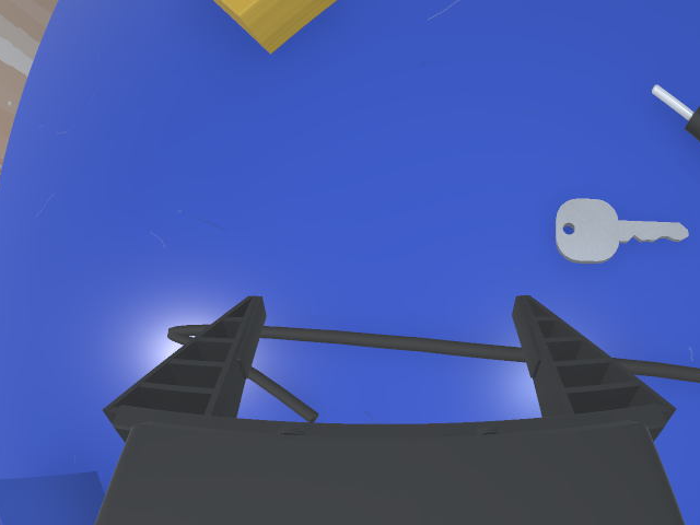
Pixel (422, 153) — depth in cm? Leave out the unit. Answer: 15.7
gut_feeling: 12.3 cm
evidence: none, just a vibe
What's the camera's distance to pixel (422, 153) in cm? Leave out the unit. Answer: 15.7
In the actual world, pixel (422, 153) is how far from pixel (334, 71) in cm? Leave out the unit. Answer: 6.2
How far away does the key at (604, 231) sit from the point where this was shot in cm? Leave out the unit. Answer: 12.3
